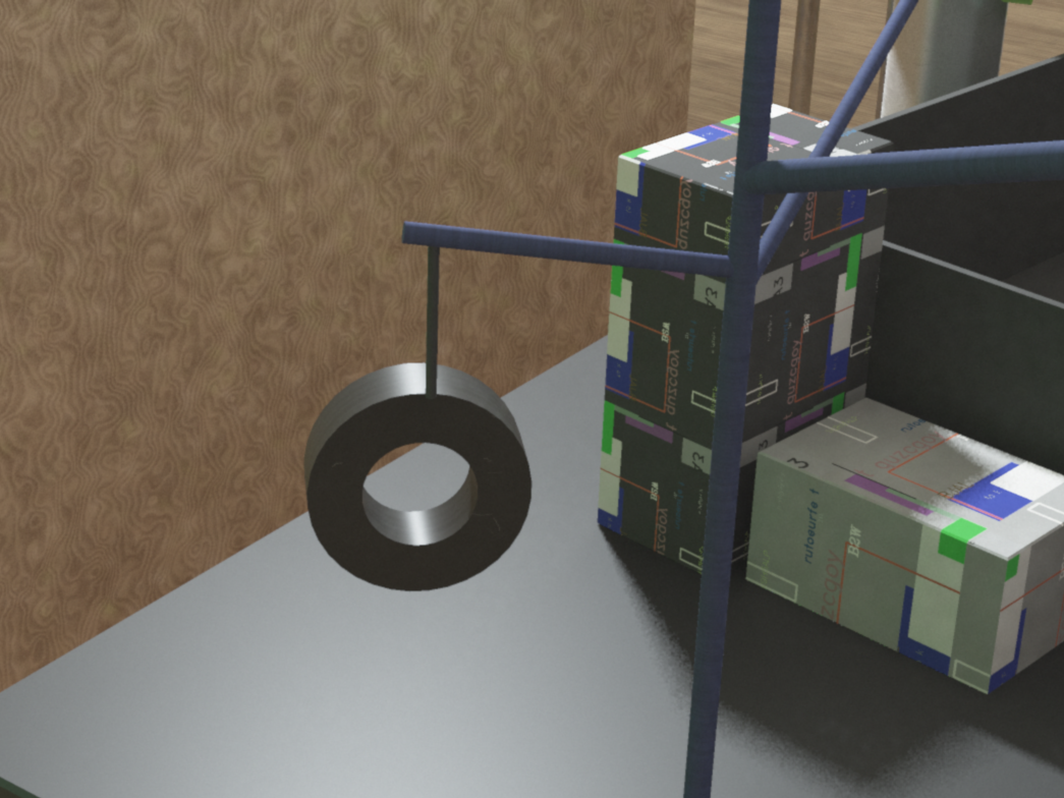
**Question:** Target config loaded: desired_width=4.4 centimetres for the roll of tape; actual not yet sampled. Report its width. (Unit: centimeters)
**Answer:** 6.1 centimetres.

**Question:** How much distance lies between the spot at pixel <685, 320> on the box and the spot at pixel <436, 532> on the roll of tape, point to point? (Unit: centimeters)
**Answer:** 26.6 centimetres.

